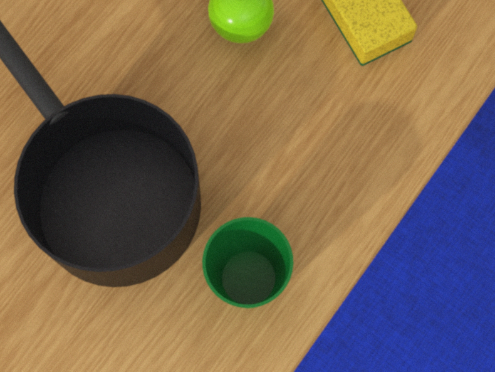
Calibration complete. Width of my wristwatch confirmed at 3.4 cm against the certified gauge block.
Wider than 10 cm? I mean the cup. No.
